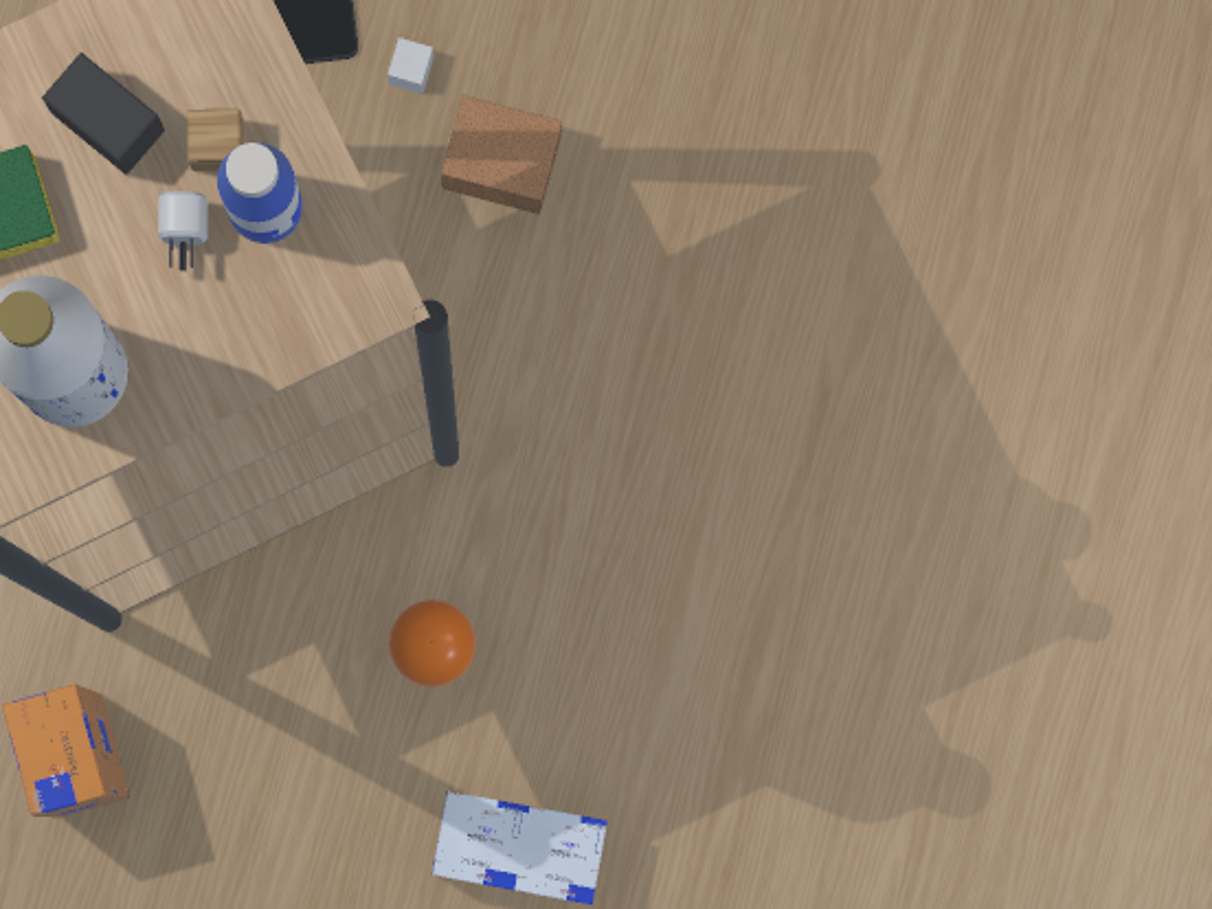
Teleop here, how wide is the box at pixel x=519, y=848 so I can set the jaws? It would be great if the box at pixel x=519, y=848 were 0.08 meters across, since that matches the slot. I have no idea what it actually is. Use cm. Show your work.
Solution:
Depth ≈ 250.3 cm
Opposite edges: (512, 887), (527, 807)
Span in the image = √((527 - 512)² + (887 - 807)²) = 81 px
Focal length ≈ 3110 px
Actual span = depth × span in the image / focal length = 250.3 × 81 / 3110 = 6.5 cm
